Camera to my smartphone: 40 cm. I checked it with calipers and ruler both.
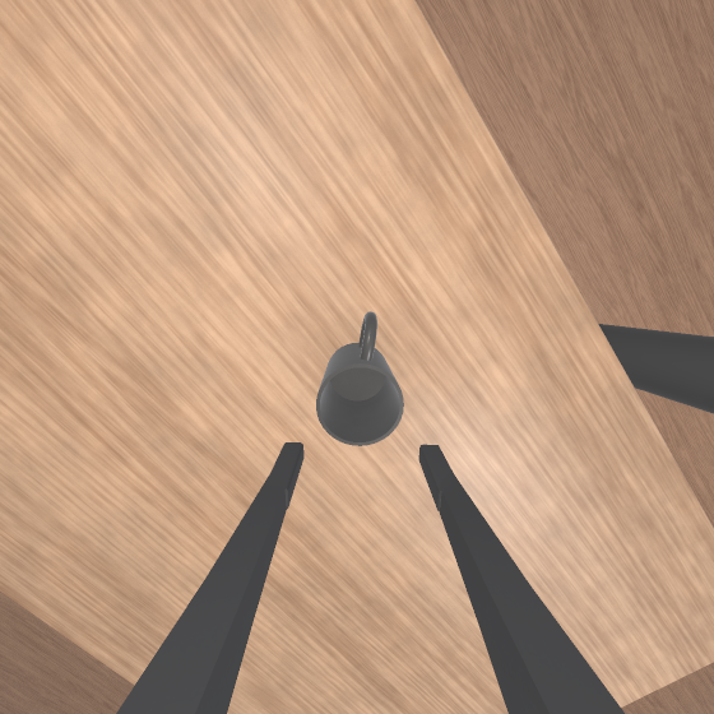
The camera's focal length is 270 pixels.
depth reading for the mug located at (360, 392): 30 cm.
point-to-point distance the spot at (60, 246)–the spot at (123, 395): 16 cm.
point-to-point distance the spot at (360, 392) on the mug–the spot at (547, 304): 22 cm.
